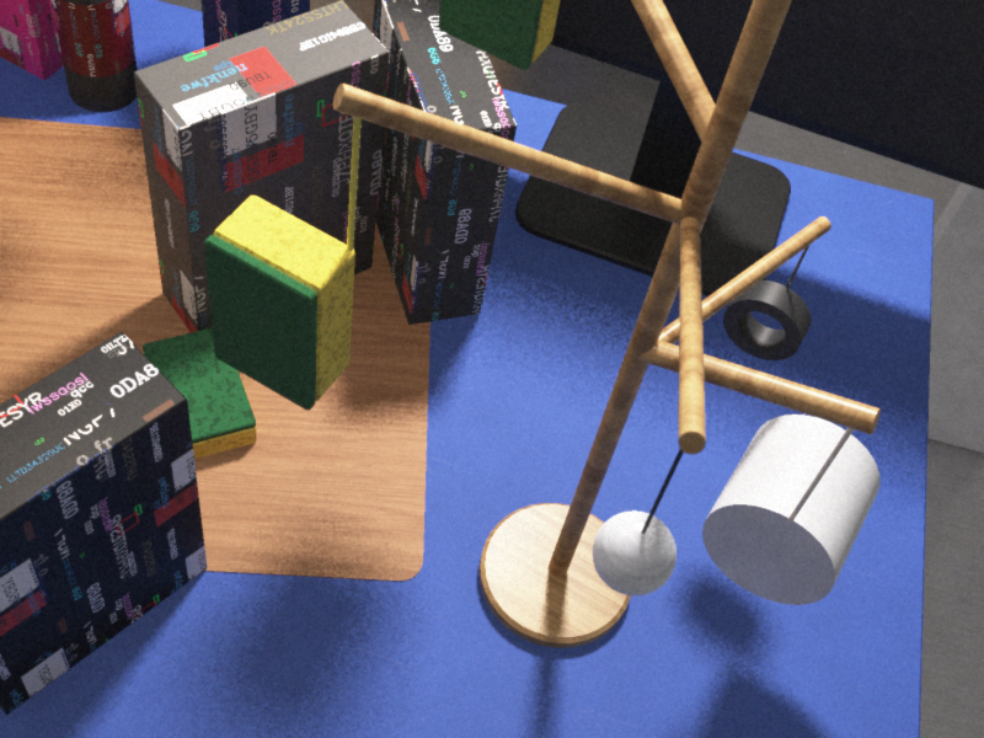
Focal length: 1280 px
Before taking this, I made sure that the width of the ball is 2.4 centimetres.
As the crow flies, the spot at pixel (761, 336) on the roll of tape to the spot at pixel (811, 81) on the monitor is 19.7 centimetres.
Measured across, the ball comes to 2.4 centimetres.
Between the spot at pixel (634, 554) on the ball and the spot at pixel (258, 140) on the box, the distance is 37 centimetres.
